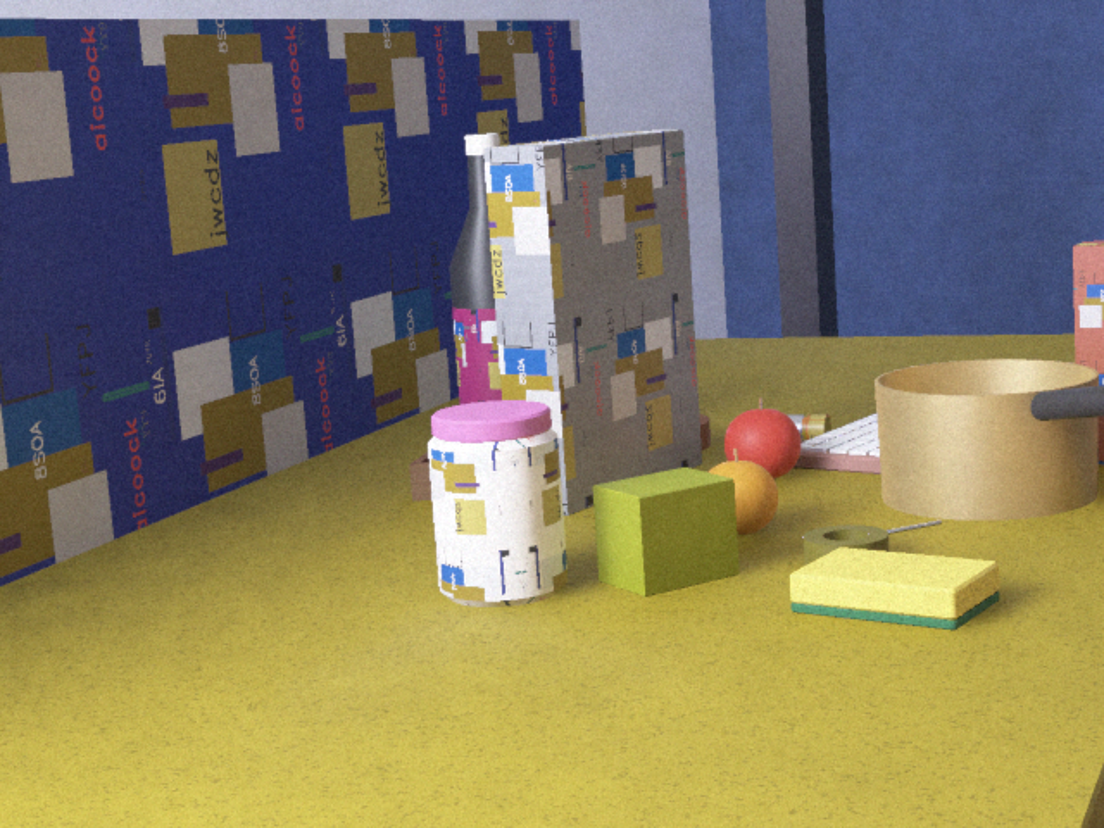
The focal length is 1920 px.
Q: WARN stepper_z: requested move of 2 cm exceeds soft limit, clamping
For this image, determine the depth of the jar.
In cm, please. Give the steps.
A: Actual size ~ 13.8 cm
Opposite edges: (490, 403), (504, 606)
Size in pixels = sqrt((504 - 490)**2 + (606 - 403)**2) = 203 px
Distance = focal length * actual size / size in pixels = 1920 * 13.8 / 203 = 130.5 cm
